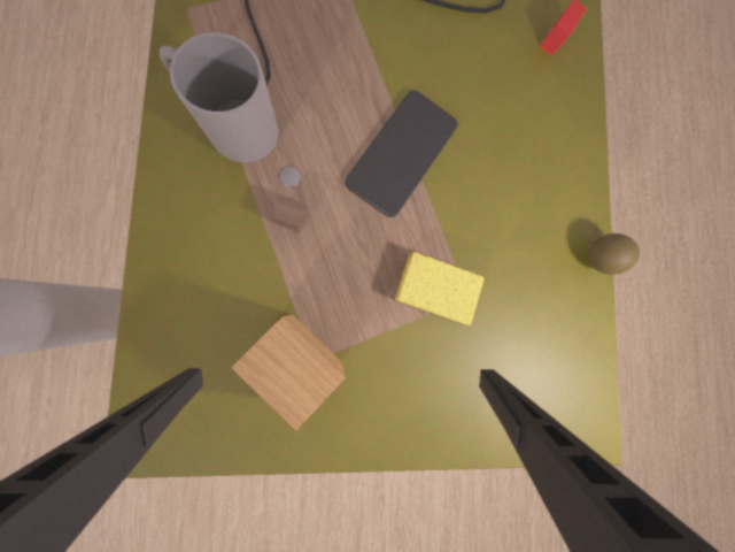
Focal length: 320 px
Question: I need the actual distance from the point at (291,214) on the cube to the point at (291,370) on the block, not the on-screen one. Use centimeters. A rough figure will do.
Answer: about 17 cm

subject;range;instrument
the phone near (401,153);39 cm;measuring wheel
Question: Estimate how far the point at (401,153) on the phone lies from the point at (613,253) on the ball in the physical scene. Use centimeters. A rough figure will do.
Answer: about 28 cm

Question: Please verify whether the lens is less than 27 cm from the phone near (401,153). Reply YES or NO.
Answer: NO

